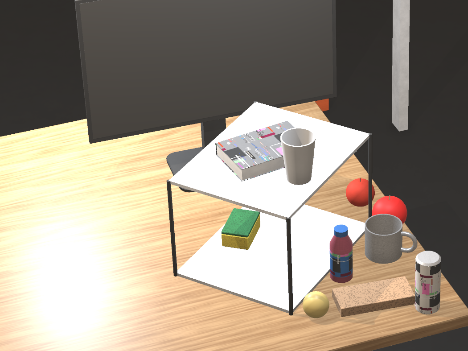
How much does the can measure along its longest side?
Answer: That's around 0.5 ft.
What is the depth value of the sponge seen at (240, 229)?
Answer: 13.1 ft from the camera.
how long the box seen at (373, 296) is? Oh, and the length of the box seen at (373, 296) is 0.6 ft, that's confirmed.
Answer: It's 0.6 ft long.
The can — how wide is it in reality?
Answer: 0.2 ft
